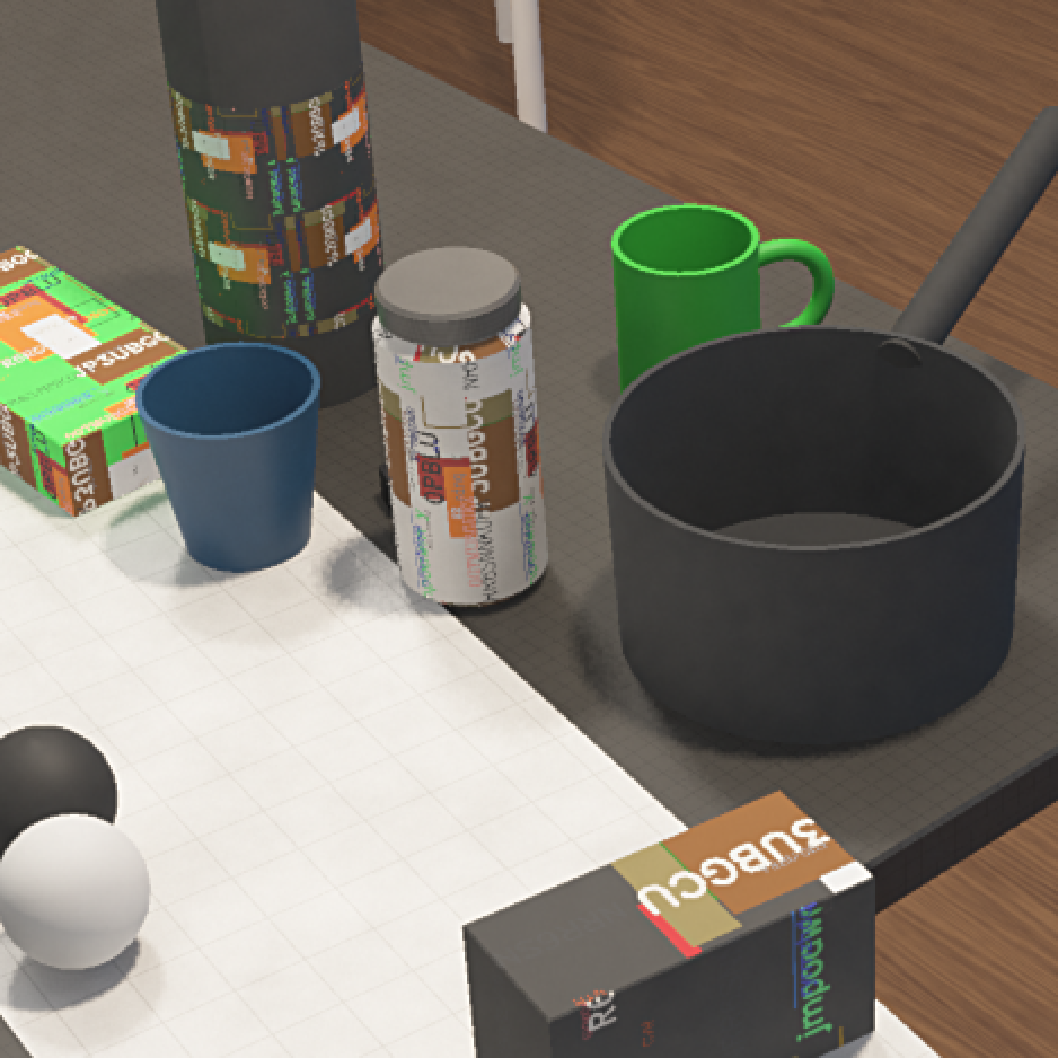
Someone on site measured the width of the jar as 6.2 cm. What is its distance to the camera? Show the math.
Actual size = 6.2 cm, as given
Edges: (385, 434), (535, 419)
Apparent size = √((535 − 385)² + (434 − 419)²) = 151 px
Focal length ≈ 3180 px
Depth = focal length × actual size ÷ apparent size = 3180 × 6.2 ÷ 151 = 130.6 cm
